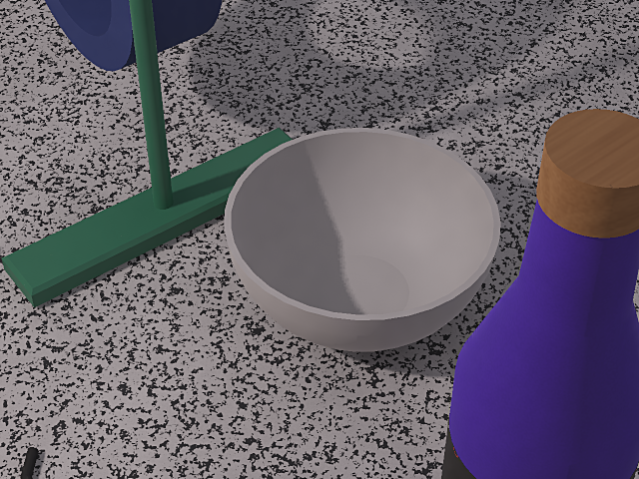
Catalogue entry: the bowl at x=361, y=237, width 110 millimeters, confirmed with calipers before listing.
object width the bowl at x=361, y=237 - 110 millimeters.
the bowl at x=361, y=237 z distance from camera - 563 millimeters.
